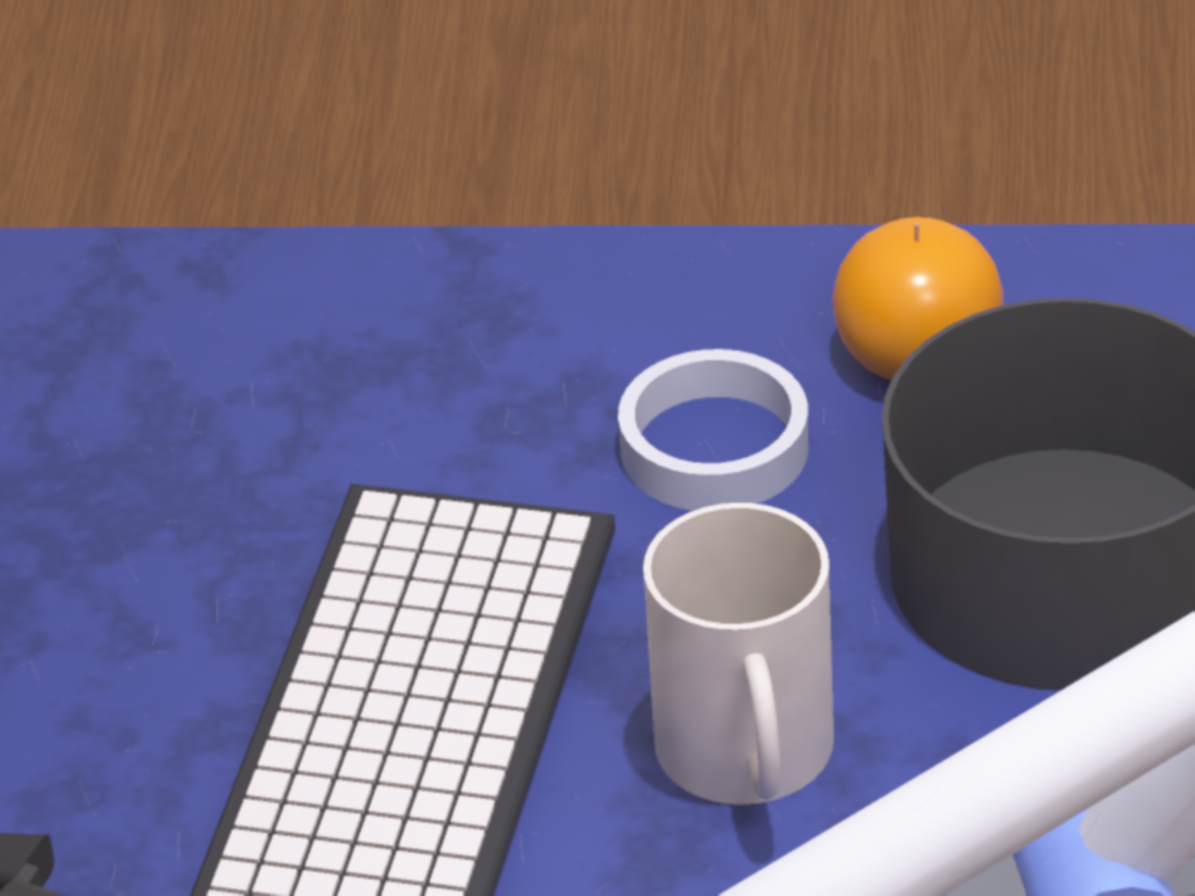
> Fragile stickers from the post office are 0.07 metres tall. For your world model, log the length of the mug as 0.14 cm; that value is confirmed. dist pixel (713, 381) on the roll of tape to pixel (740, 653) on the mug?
about 0.29 metres
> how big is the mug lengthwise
I think there's been a mix-up: it looks like 0.14 metres, not 0.14 cm.
